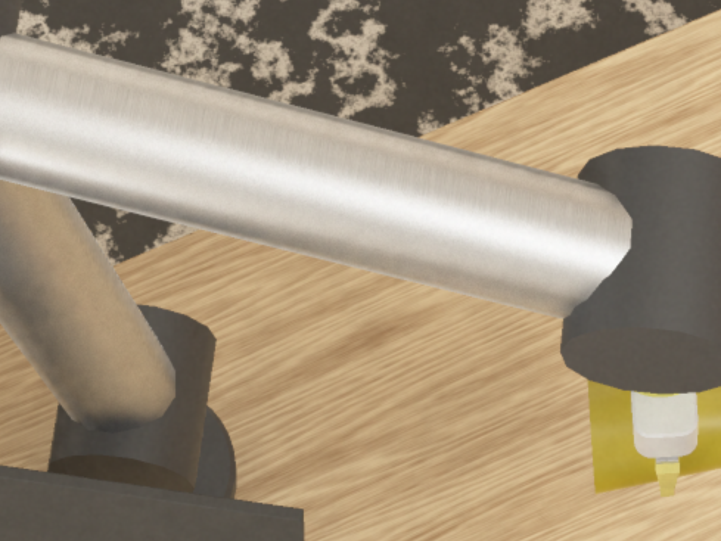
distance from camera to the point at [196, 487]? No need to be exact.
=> ~7 feet
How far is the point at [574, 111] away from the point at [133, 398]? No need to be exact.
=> ~2 feet
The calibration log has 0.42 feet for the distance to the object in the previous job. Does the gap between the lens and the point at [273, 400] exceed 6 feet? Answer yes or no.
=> yes
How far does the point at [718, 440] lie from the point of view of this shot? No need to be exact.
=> ~6 feet
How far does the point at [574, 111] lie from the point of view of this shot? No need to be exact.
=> ~8 feet
